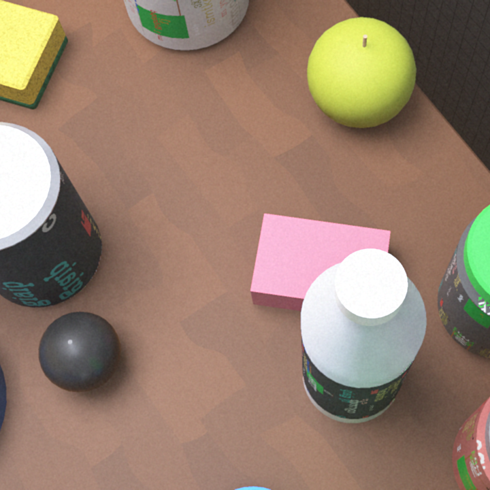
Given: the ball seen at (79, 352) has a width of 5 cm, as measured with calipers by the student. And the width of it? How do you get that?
True size = 5.0 cm (your figure)
Answer: 5.0 cm
